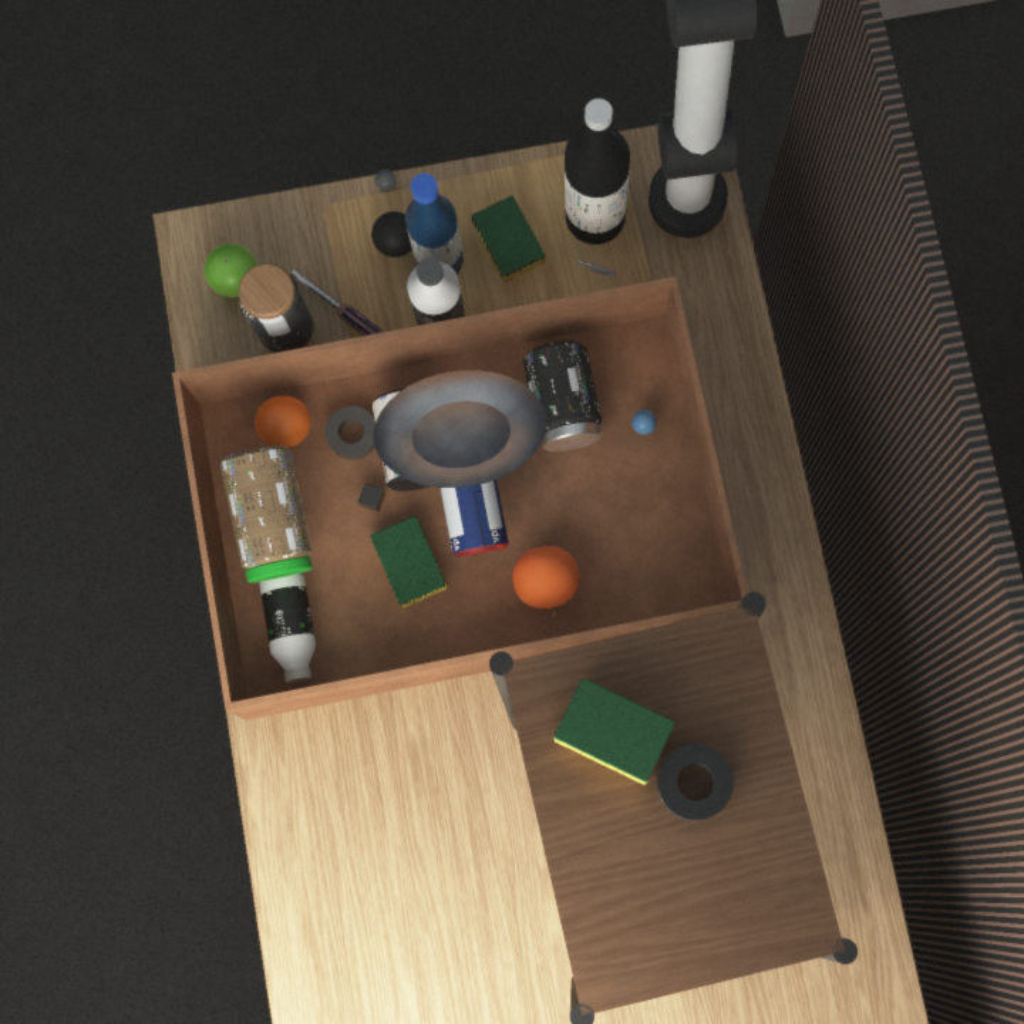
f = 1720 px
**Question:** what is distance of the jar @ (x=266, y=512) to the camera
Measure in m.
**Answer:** Approximately 1.95 meters

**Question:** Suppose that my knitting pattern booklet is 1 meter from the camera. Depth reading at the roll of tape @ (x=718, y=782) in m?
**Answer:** Approximately 1.47 meters

